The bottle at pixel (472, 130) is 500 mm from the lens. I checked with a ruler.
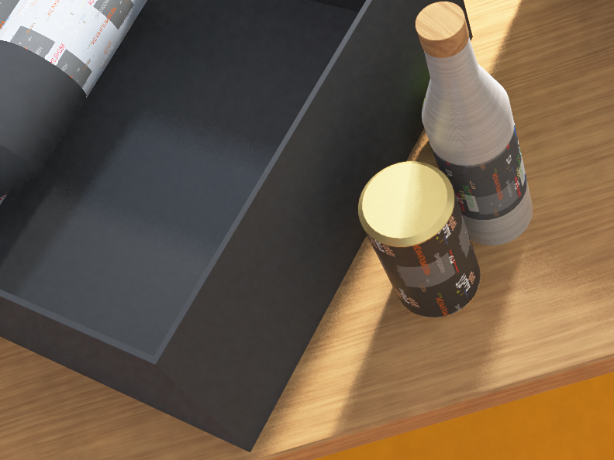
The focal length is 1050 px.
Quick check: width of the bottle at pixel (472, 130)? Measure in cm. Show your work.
Distance = 50.0 cm (from the question)
Edges: (428, 137), (510, 109)
Size in pixels = sqrt((510 - 428)^2 + (137 - 109)^2) = 87 px
Real size = distance * size in pixels / focal length = 50.0 * 87 / 1050 = 4.1 cm
